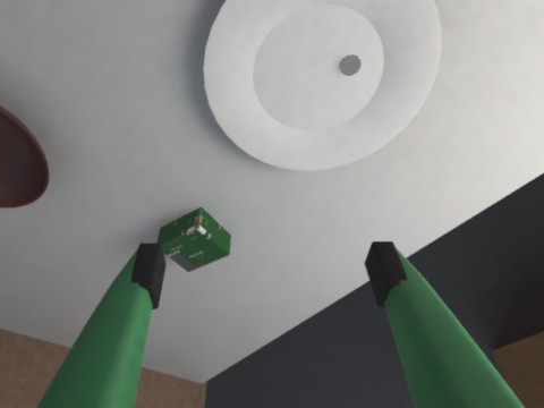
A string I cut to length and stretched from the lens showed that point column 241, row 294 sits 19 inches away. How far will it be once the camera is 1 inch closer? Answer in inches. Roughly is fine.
That comes to 18 inches.
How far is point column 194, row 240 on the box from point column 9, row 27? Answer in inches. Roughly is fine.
Straight line: 9 inches.
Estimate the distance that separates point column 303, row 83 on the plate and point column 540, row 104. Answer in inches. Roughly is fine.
8 inches
